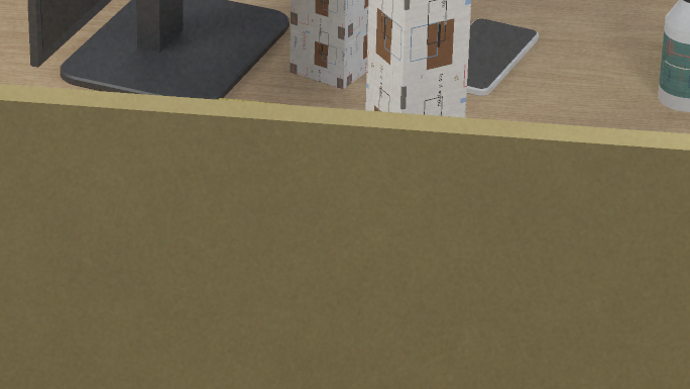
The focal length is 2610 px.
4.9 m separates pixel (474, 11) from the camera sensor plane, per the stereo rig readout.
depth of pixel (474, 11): 4.9 m
